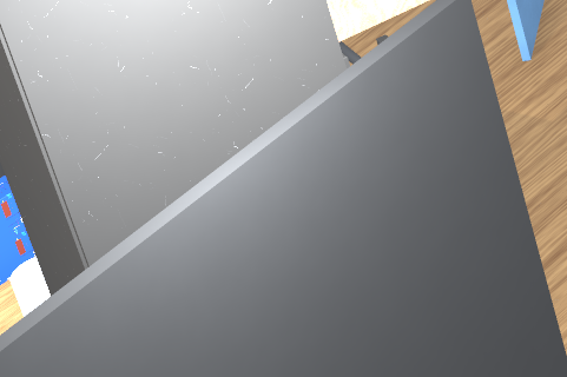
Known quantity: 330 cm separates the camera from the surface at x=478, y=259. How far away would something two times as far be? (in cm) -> It works out to 660 cm.
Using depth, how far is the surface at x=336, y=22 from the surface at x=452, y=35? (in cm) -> It comes to 13 cm.
